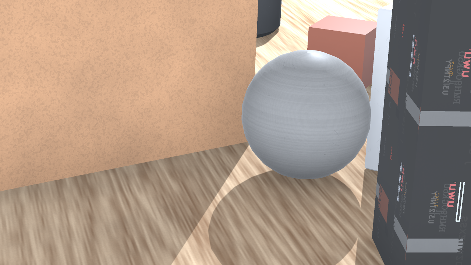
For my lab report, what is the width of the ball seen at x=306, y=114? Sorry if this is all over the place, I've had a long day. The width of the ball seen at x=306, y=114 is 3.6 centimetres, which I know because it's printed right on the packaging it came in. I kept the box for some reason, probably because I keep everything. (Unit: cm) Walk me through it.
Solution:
True size = 3.6 cm (from the question)
So the width is 3.6 cm.
